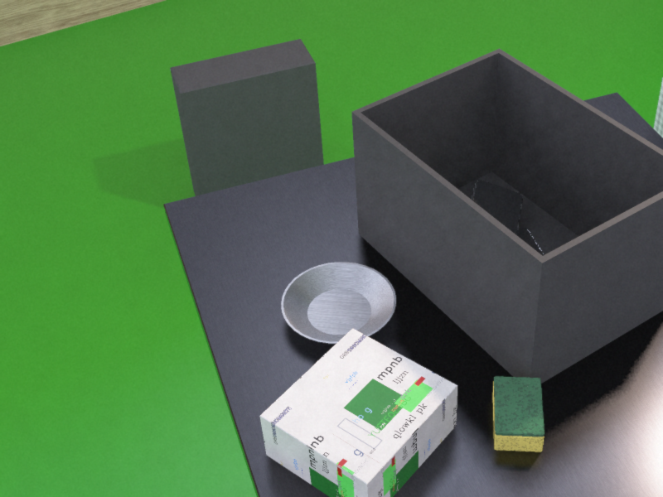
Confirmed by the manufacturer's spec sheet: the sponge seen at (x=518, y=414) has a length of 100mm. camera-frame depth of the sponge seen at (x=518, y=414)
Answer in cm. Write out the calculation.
Real size ~ 10.0 cm (from the question)
Edges: (518, 377), (518, 450)
Size in the image = 450 - 377 = 73 px
Focal length ~ 1020 px
Depth = focal length * real size / size in the image = 1020 * 10.0 / 73 = 139.7 cm
